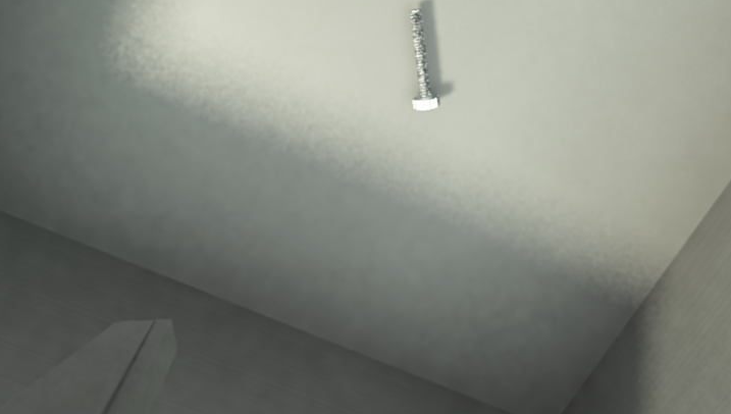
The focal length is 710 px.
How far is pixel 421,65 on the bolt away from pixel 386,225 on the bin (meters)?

approx. 0.048m

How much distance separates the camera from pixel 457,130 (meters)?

approx. 0.195m

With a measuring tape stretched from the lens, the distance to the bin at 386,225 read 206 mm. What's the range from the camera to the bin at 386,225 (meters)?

0.206m

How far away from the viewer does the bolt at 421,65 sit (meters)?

approx. 0.183m

